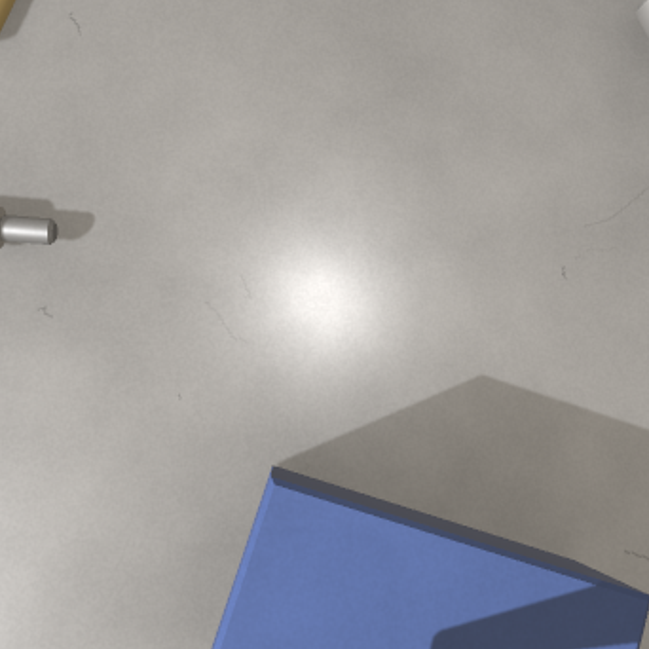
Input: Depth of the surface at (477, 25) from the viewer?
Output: Somewhere near 7.5 inches.
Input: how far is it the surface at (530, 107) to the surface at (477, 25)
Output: Approximately 0.9 inches.
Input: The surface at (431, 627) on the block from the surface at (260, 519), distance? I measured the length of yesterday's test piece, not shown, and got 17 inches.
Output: Estimated: 1.3 inches.
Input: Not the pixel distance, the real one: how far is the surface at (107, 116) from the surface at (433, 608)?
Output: About 4.9 inches.
